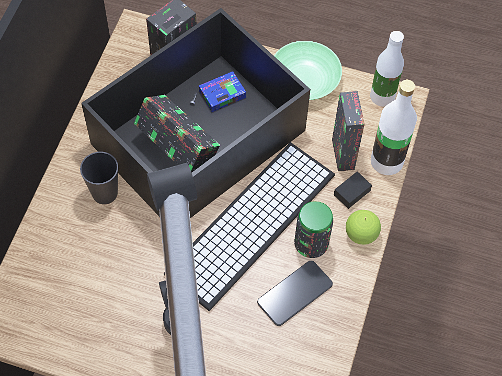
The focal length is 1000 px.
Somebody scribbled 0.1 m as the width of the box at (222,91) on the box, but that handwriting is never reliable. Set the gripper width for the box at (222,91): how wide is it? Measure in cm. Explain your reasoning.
Distance ≈ 234.8 cm
Opposite edges: (204, 99), (241, 83)
Apparent size = √((241 - 204)² + (99 - 83)²) = 40 px
Real size = distance · apparent size / focal length = 234.8 · 40 / 1000 = 9.4 cm
